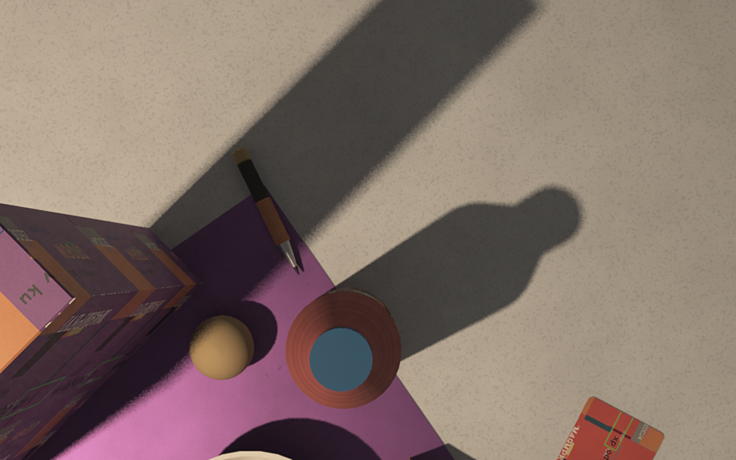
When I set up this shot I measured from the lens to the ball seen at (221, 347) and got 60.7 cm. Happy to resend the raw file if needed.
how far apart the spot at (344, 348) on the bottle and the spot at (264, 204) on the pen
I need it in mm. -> 184
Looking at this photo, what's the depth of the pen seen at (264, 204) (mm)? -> 639
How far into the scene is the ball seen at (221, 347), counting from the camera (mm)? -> 607
